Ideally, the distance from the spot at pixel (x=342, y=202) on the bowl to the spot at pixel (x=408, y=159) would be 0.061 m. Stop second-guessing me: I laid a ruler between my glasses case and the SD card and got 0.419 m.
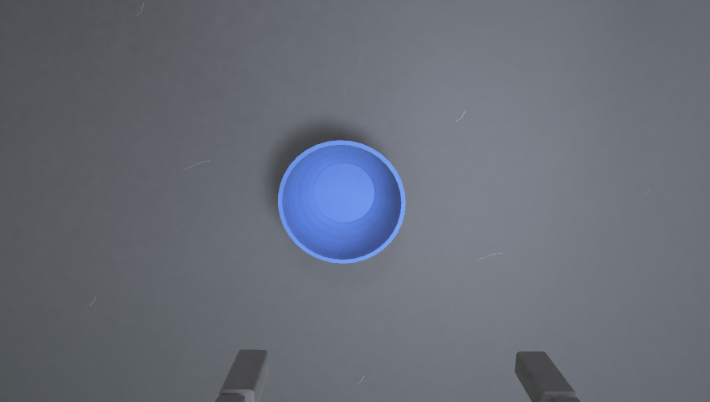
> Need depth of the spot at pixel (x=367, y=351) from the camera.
around 0.364 m
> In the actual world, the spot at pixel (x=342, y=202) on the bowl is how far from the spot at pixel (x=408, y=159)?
around 0.06 m
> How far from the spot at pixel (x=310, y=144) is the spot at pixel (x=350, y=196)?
around 0.05 m
